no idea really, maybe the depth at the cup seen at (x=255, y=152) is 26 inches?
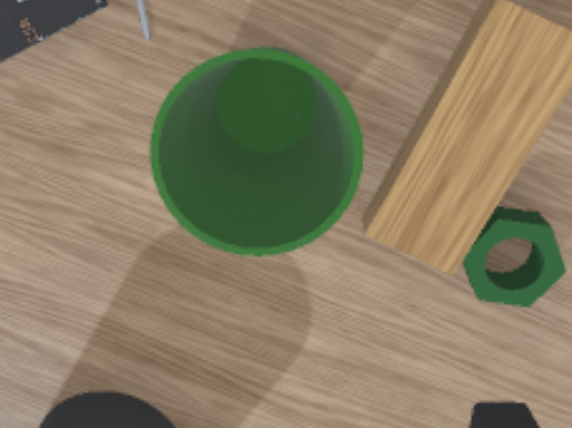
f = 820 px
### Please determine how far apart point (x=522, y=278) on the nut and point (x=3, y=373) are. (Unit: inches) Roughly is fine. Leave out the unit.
10

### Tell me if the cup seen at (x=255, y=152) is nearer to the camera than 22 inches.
yes

